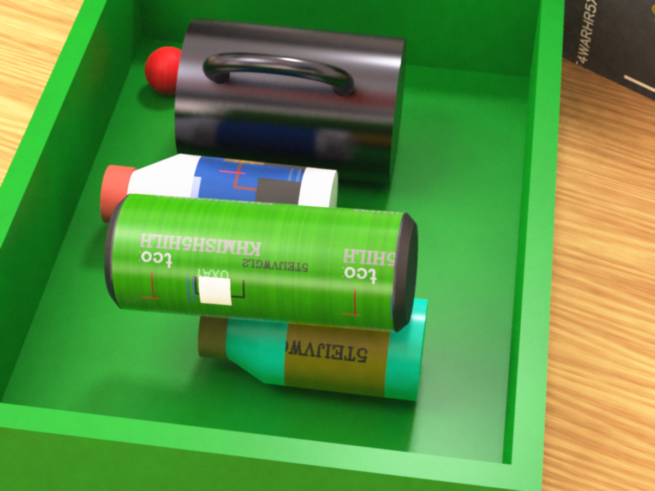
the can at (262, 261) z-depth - 668 mm.
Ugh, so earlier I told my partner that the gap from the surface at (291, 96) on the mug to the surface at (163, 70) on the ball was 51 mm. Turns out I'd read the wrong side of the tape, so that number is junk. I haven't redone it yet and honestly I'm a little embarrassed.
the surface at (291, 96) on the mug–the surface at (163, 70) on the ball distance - 116 mm.
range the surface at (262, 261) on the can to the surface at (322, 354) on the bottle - 63 mm.
